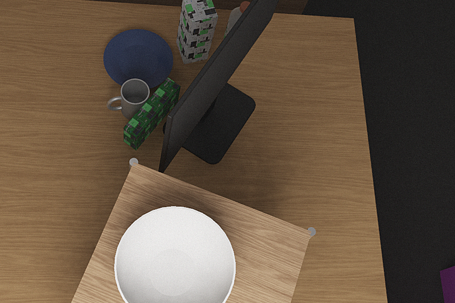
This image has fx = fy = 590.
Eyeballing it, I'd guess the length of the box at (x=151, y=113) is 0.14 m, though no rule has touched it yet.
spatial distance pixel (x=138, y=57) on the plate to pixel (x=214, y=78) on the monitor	0.428 m
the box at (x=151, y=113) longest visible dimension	0.191 m
